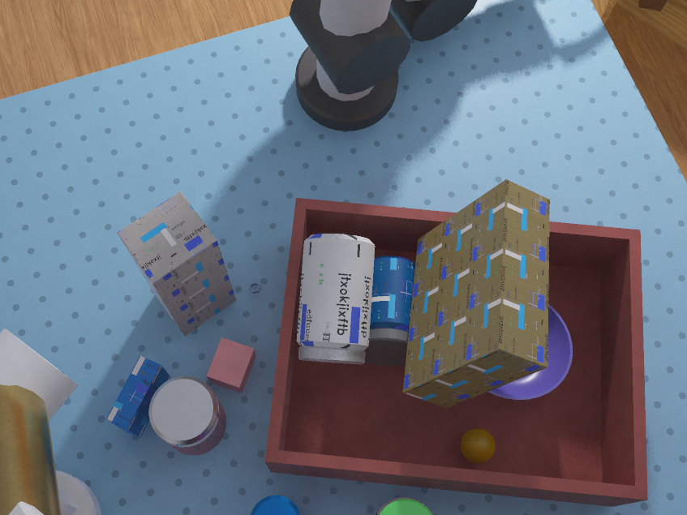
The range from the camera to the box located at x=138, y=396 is 101.7 cm.
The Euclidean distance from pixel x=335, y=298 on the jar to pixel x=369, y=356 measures 11.9 cm.
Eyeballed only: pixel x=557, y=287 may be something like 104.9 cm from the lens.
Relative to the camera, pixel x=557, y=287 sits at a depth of 114.7 cm.
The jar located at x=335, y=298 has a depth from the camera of 96.1 cm.
